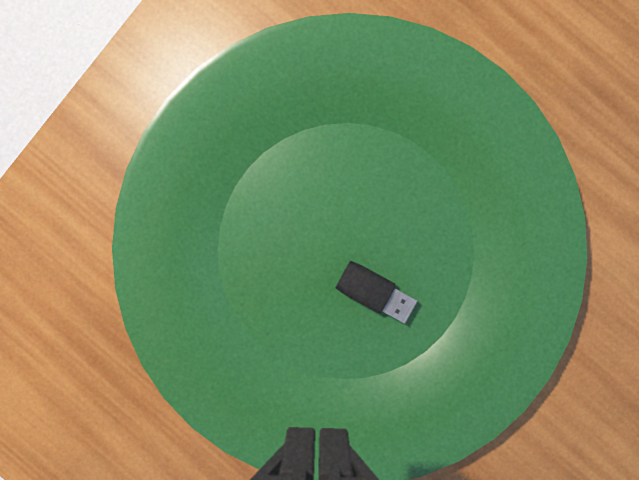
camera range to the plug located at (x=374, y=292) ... 232 millimeters
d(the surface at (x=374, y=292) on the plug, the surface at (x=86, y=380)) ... 148 millimeters
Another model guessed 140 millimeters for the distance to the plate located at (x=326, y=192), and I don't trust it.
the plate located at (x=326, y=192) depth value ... 241 millimeters
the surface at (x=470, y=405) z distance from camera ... 231 millimeters
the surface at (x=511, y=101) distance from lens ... 224 millimeters
